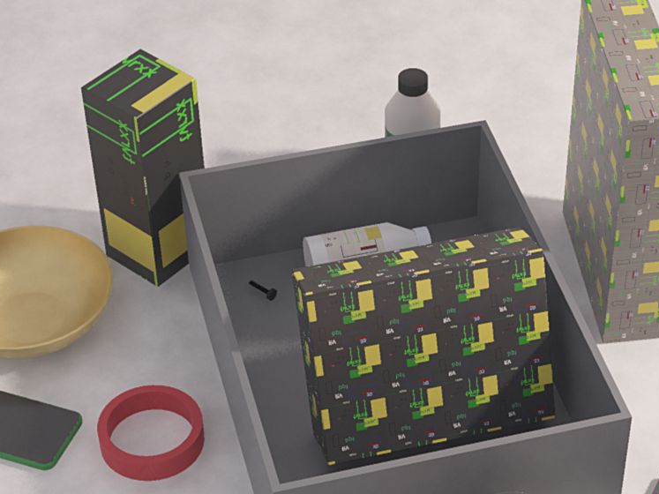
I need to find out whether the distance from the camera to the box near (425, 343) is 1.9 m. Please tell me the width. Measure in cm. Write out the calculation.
Distance from the camera ≈ 156.4 cm
Edges: (304, 368), (548, 322)
Size in pixels = √((548 − 304)² + (368 − 322)²) = 248 px
Focal length ≈ 1820 px
Real size = distance from the camera × size in pixels / focal length = 156.4 × 248 / 1820 = 21.3 cm
